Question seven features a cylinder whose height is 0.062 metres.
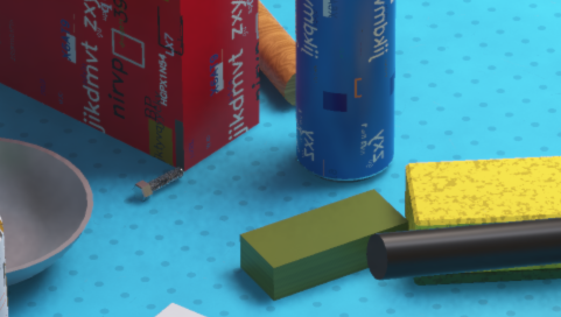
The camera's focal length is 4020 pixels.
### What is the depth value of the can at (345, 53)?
2.1 metres

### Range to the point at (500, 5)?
2.3 metres

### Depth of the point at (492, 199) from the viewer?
2.1 metres

